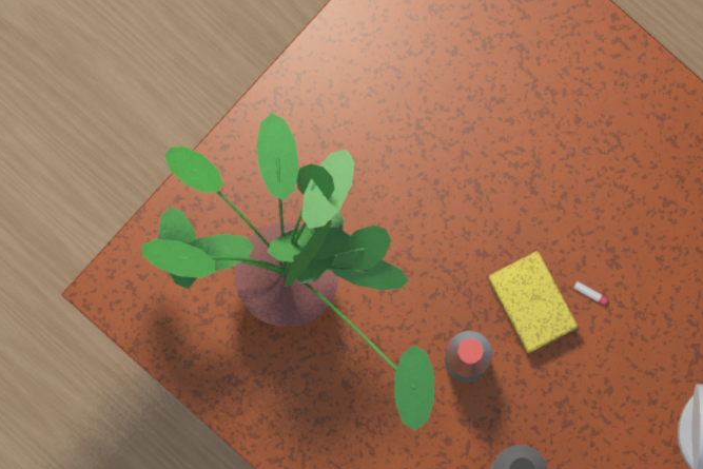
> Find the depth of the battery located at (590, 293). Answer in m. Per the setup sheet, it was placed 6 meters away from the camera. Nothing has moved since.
6 meters.
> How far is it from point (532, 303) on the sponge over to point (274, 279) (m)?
0.43 meters.
